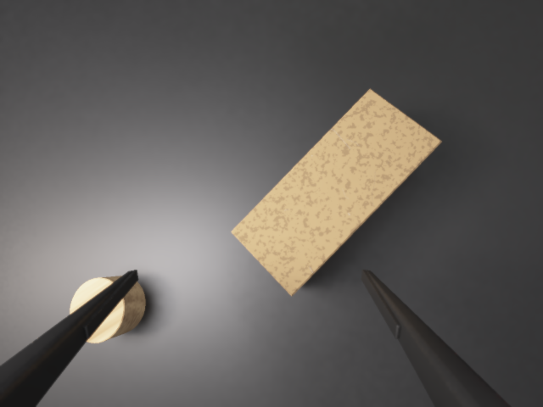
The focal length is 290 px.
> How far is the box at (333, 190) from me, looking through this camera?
16.2 cm
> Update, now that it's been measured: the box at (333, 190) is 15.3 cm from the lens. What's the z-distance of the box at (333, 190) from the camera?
15.3 cm
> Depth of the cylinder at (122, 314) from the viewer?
18.3 cm
